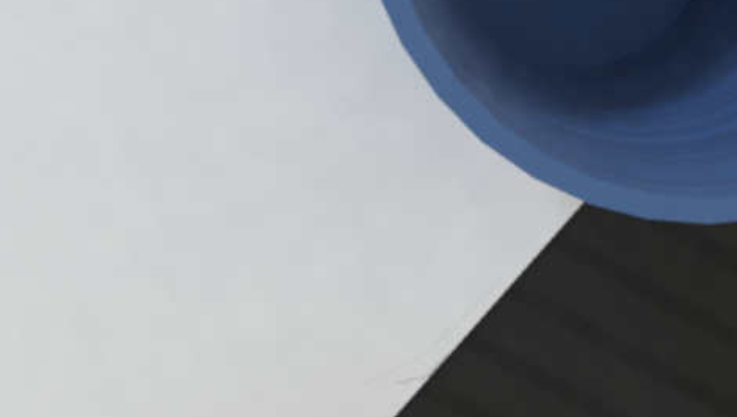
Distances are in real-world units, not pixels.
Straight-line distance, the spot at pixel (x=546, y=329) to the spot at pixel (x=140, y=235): 9 centimeters.
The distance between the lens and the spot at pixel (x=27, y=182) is 19 centimeters.
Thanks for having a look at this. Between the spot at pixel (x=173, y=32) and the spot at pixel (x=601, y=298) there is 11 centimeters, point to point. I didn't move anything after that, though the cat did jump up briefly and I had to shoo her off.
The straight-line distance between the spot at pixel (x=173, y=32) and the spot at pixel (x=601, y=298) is 11 centimeters.
